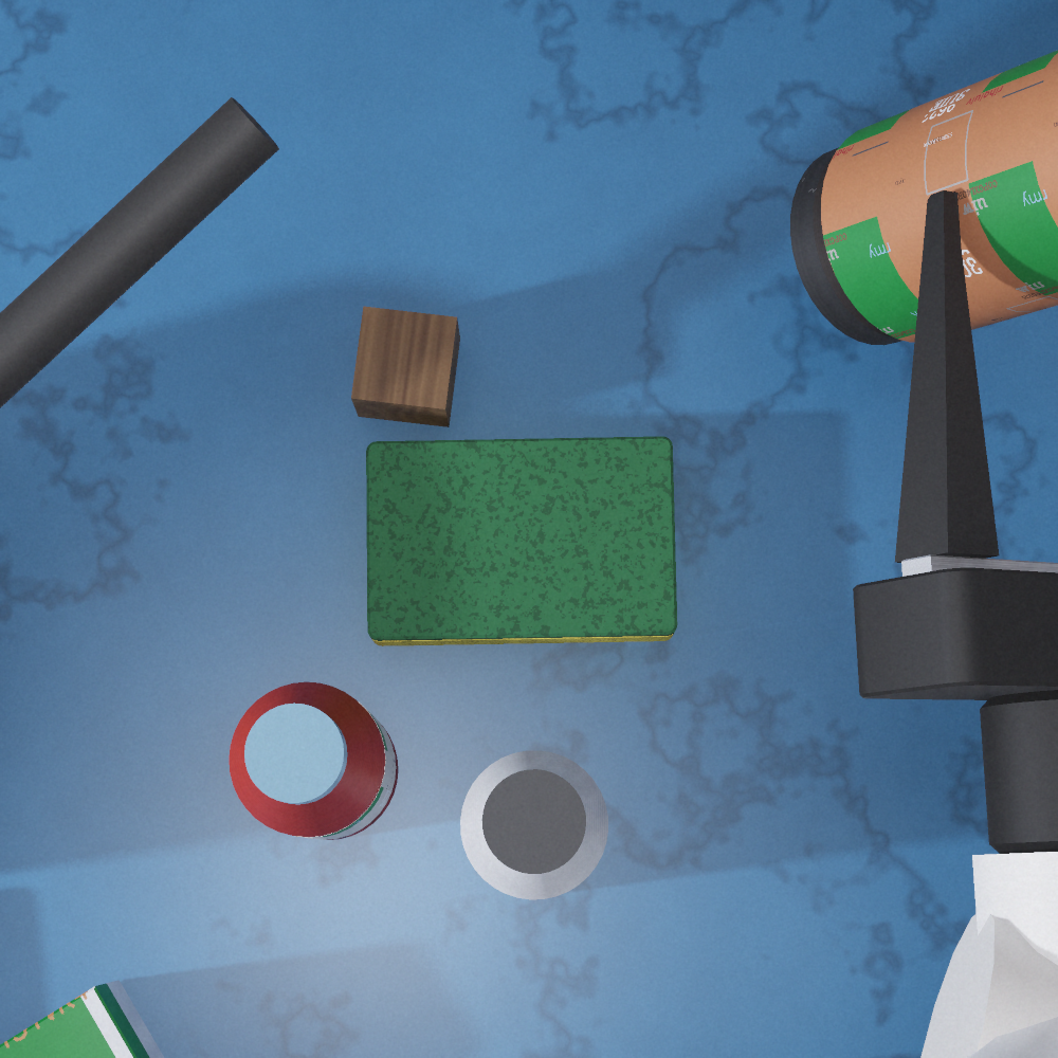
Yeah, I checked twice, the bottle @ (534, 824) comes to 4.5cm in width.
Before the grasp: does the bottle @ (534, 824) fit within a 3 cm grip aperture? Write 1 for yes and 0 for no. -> 0
